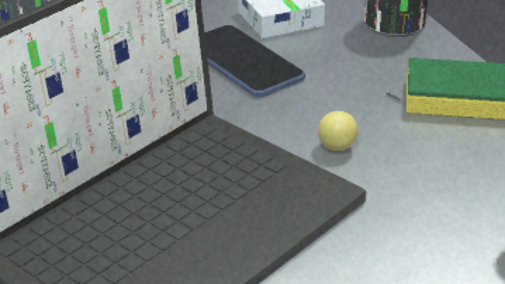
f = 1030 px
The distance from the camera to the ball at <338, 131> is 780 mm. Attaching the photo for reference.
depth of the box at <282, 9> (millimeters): 943
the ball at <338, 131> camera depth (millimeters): 780
